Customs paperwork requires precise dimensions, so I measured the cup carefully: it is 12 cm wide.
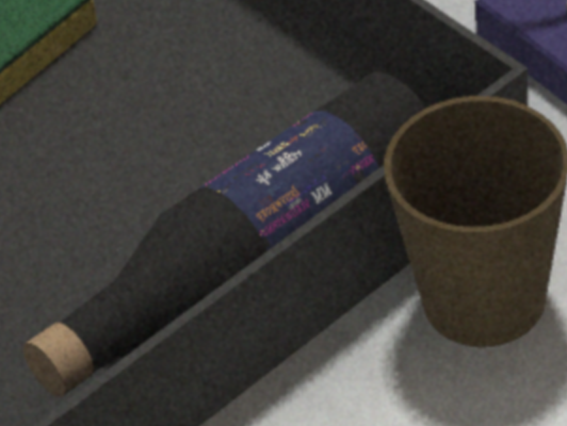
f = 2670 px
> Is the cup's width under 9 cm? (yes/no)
No
